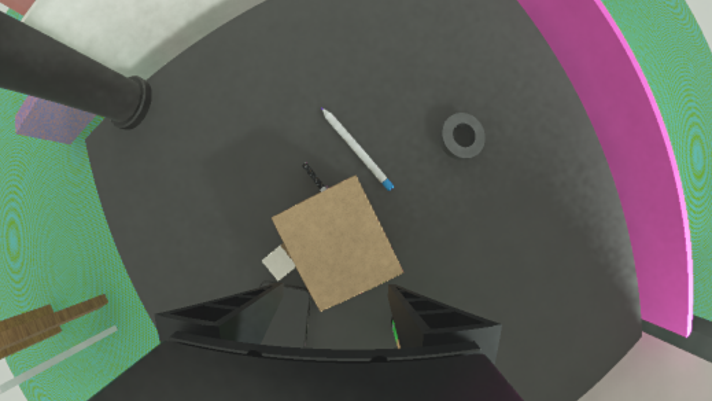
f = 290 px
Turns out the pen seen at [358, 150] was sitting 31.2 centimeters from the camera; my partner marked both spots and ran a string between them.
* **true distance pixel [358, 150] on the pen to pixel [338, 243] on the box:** 11.6 centimeters.
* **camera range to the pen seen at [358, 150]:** 31.2 centimeters.
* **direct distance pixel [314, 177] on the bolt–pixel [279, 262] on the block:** 9.9 centimeters.
